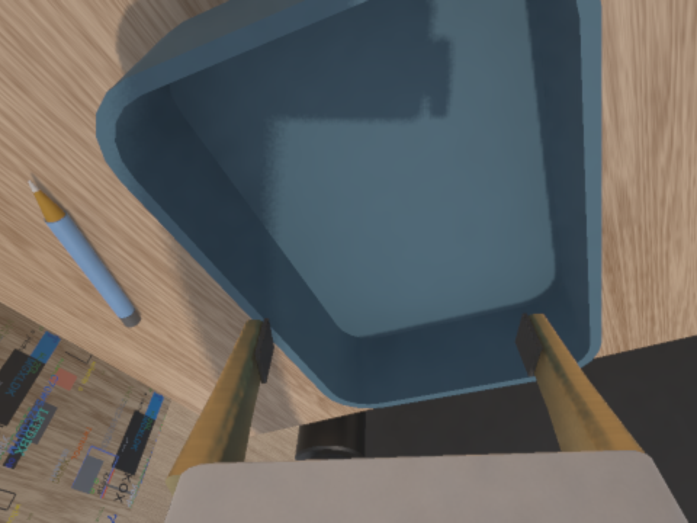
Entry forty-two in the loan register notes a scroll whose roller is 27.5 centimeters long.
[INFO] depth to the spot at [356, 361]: 36.7 centimeters
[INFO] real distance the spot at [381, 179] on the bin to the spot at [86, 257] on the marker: 21.5 centimeters
